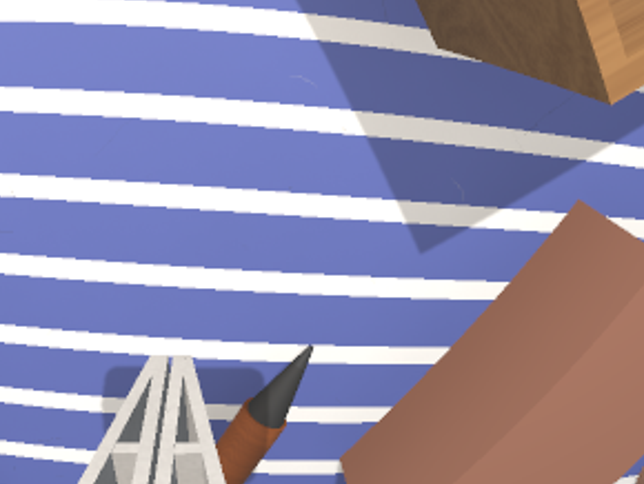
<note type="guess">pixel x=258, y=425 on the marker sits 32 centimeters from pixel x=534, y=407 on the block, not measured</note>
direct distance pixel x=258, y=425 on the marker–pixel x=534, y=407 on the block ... 7.7 centimeters
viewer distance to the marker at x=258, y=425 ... 17.5 centimeters
